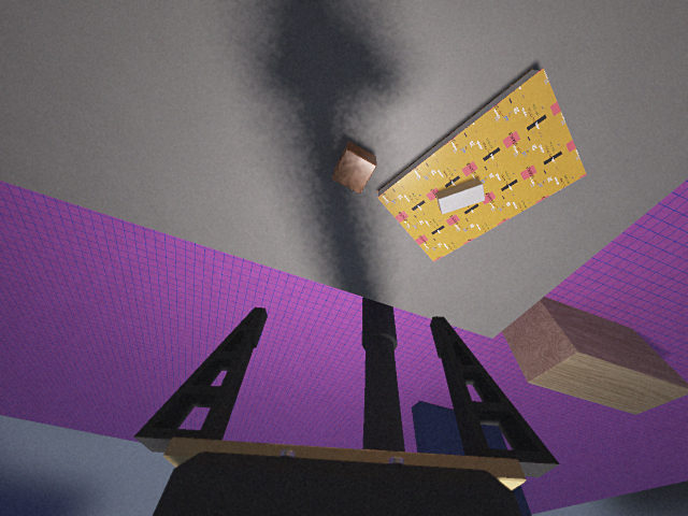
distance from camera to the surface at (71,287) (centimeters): 163
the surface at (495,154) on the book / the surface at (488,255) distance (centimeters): 20
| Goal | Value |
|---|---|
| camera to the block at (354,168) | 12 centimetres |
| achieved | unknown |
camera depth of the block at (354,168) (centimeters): 37
